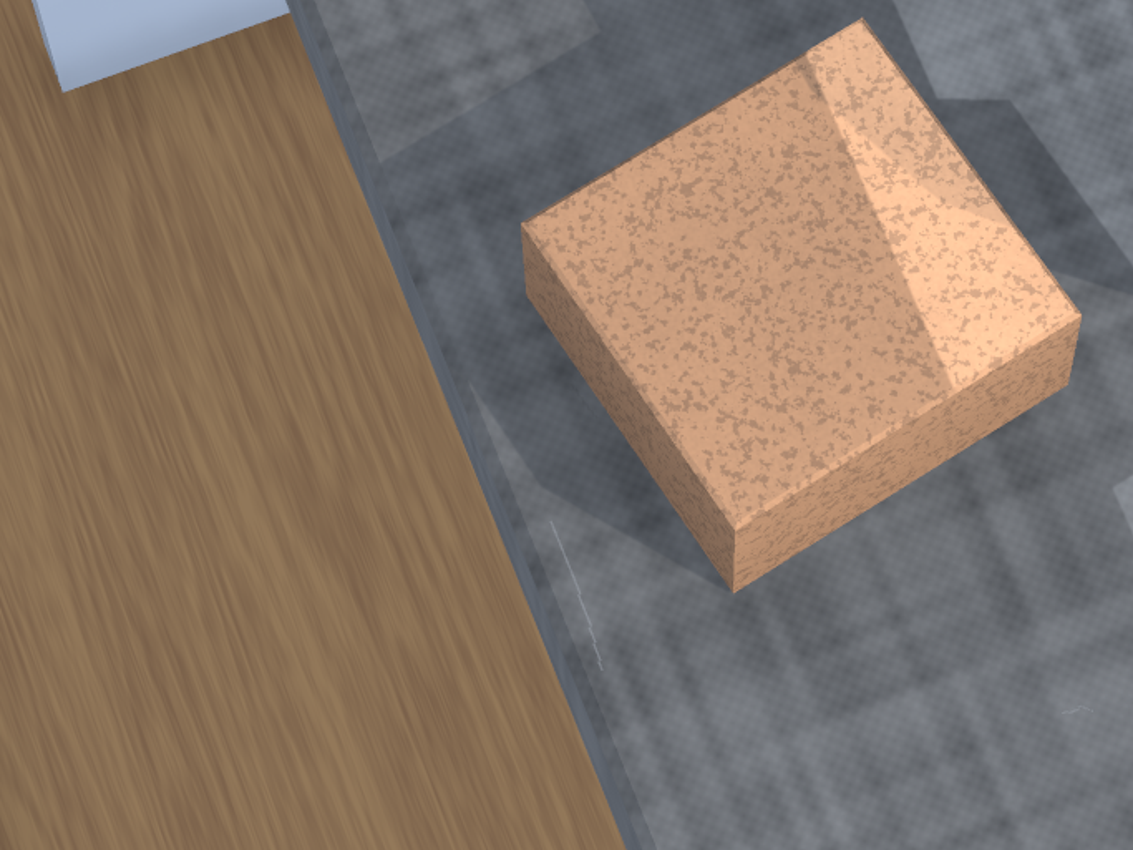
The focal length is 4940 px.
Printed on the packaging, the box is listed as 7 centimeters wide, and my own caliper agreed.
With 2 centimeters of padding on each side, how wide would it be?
Going by the figure you gave, it's 11 centimeters.

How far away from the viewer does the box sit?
76.2 centimeters from the camera.

